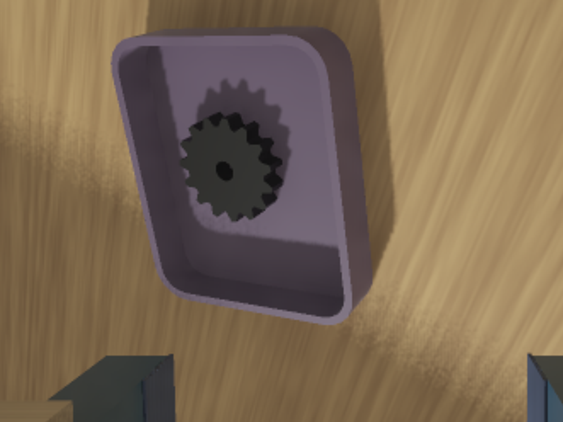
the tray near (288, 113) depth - 267 millimetres
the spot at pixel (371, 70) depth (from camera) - 244 millimetres
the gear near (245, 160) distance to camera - 276 millimetres
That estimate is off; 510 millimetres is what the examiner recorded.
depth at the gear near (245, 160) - 510 millimetres
